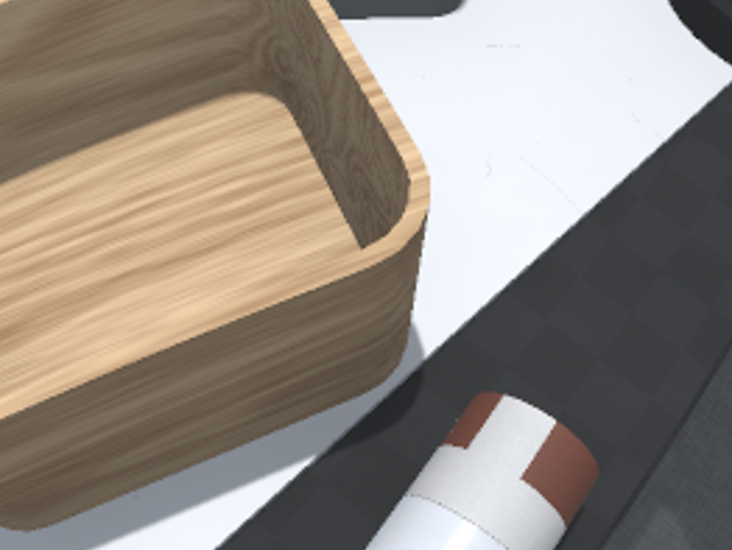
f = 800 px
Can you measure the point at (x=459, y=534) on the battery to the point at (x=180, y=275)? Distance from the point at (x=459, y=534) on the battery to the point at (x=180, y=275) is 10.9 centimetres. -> 10.9 centimetres
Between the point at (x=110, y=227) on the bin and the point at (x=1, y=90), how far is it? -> I get 5.2 centimetres.
